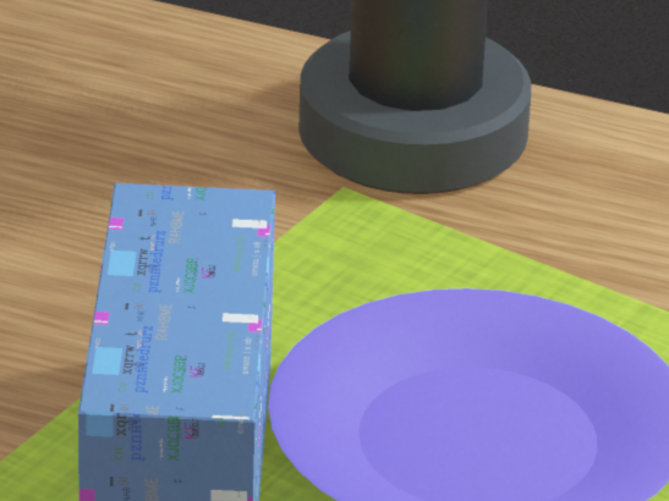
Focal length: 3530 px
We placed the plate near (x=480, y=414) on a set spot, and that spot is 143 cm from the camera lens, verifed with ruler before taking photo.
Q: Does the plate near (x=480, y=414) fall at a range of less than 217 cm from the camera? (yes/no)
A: Yes
